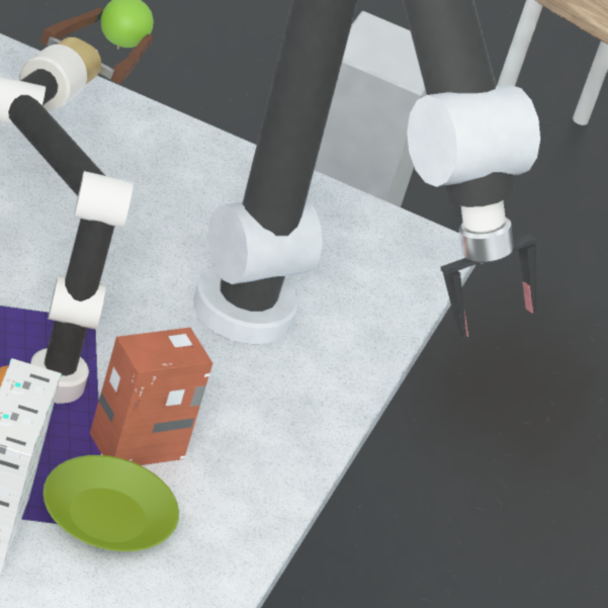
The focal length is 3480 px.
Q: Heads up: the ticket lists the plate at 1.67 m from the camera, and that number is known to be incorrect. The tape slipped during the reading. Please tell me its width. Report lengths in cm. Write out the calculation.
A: Depth ≈ 414.6 cm
Edges: (45, 481), (176, 524)
Span in pixels = √((176 - 45)² + (524 - 481)²) = 138 px
Real span = depth · span in pixels / focal length = 414.6 · 138 / 3480 = 16.4 cm
